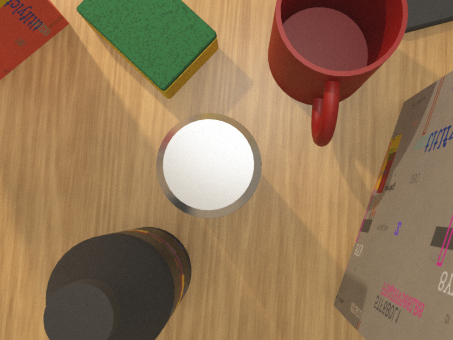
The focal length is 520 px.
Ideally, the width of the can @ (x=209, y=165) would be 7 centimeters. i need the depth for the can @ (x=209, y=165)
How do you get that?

Actual span: about 5.2 cm
Opposite edges: (161, 189), (255, 142)
Span in the image = sqrt((255 - 161)^2 + (189 - 142)^2) = 105 px
Distance from the camera = focal length * actual span / span in the image = 520 * 5.2 / 105 = 25.8 cm
